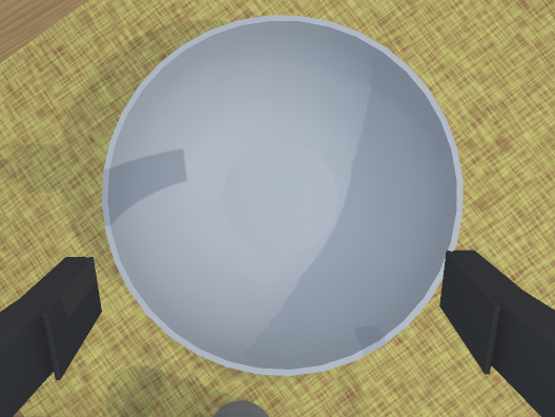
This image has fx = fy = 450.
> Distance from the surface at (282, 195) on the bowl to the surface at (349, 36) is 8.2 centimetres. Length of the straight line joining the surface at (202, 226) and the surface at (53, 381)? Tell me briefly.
11 centimetres
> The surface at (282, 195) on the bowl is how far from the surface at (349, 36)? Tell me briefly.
I get 8.2 centimetres.
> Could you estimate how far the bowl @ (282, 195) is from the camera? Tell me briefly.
The camera is 22.5 centimetres from the bowl @ (282, 195).
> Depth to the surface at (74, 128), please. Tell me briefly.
The depth is 23 centimetres.
